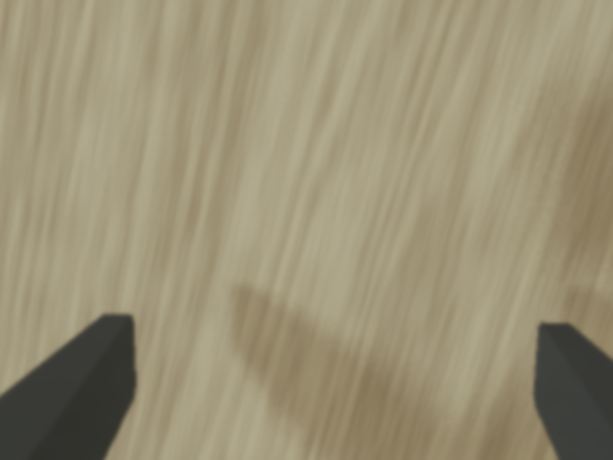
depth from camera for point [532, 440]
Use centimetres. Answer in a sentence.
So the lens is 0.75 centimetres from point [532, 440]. 0.75 centimetres can't be right. It looks like about 18.9 centimetres.
